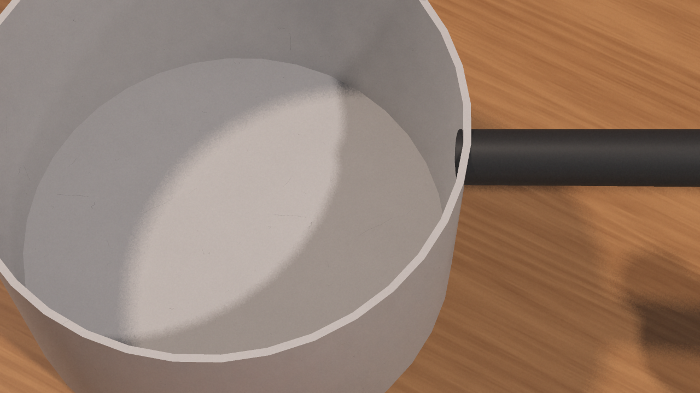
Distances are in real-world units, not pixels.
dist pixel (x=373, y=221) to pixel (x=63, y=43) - 15.7 cm
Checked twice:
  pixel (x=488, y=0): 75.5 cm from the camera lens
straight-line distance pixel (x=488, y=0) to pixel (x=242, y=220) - 15.2 cm
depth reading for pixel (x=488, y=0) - 75.5 cm
